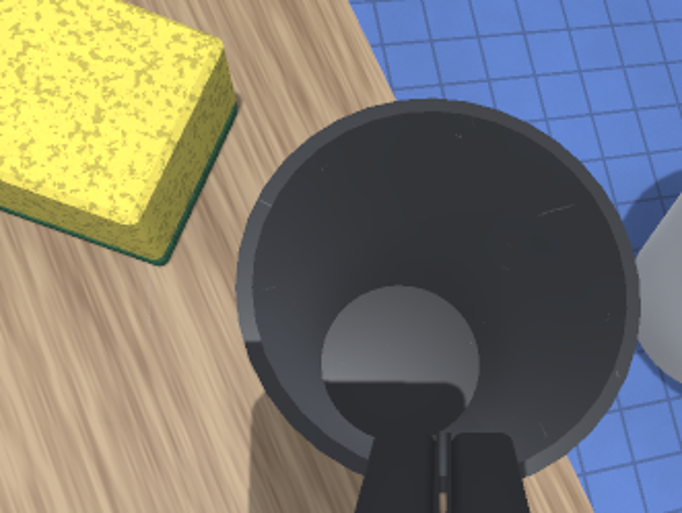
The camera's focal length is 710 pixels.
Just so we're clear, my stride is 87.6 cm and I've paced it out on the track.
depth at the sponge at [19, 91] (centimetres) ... 20.7
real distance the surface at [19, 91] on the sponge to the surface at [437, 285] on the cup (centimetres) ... 12.6
